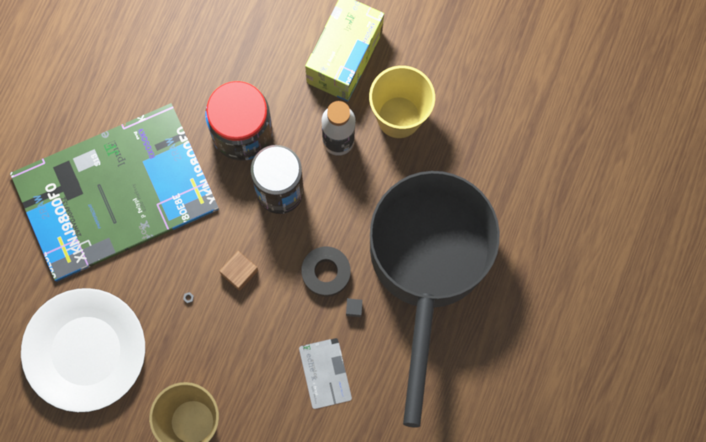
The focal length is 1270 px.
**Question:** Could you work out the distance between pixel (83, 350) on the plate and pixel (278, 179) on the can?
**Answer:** 0.36 m

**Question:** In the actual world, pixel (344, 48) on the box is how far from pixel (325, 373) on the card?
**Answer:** 0.44 m

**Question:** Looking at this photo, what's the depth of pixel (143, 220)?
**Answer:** 1.74 m

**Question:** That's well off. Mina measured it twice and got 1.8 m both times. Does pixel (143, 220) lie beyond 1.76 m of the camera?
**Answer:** yes

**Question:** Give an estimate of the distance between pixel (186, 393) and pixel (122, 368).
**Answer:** 0.11 m

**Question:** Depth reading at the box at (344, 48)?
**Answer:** 1.79 m

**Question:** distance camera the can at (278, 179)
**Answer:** 1.7 m

